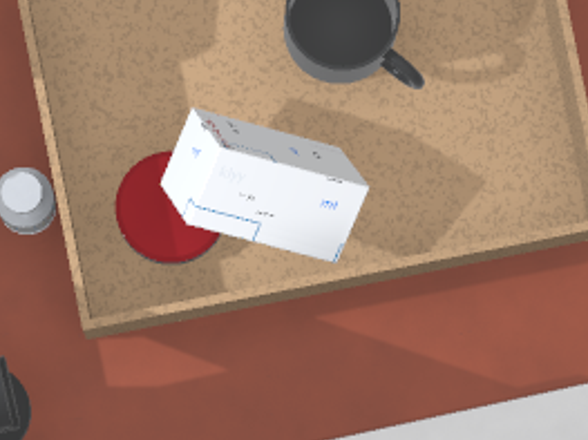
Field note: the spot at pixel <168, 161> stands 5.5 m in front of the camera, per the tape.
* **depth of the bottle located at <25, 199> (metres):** 5.38
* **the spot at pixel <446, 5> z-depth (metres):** 5.57
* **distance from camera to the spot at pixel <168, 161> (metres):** 5.5
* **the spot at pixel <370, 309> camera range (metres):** 5.54
